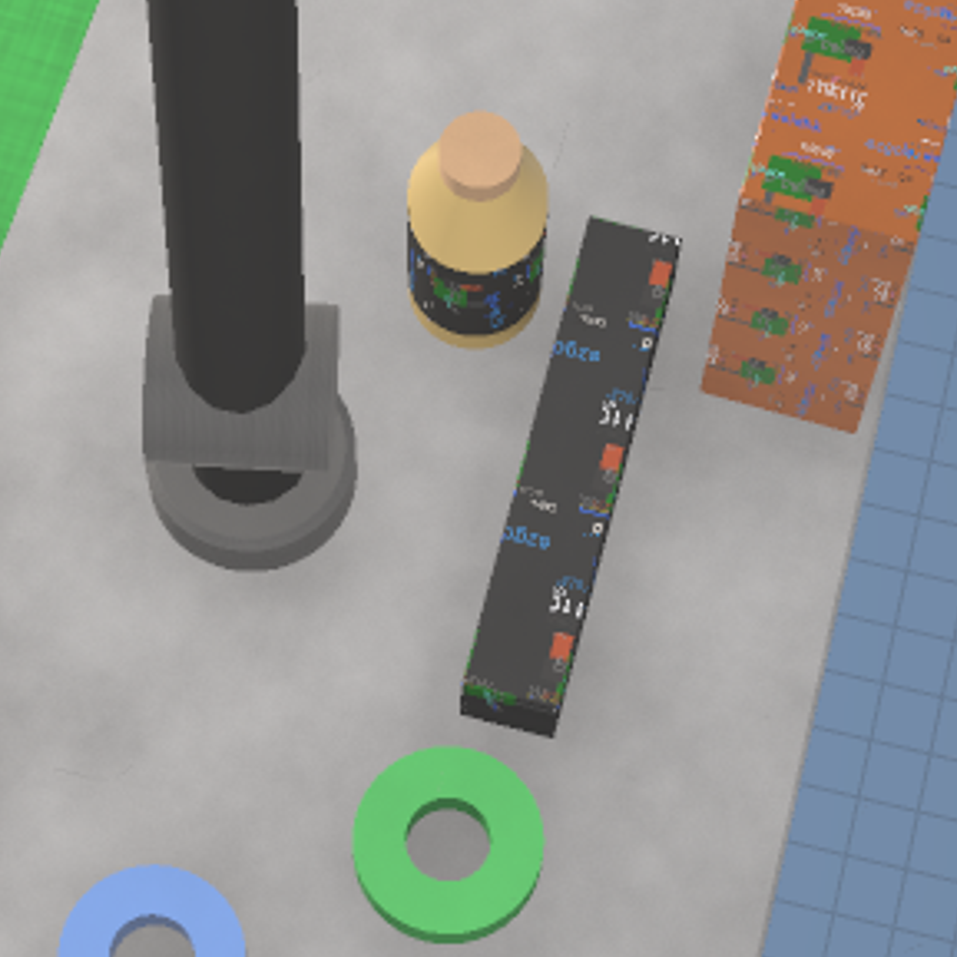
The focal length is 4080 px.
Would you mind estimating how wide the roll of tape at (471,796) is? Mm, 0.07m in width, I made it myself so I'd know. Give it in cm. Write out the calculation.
Physical span ≈ 7.0 cm (as stated)
No estimate is needed, so the answer is 7.0 cm.
